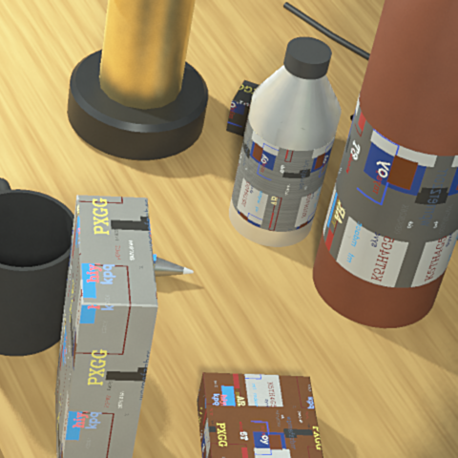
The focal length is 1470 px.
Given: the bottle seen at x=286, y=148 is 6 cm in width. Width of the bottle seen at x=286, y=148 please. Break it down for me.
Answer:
True size ≈ 6.0 cm (your figure)
Answer: 6.0 cm
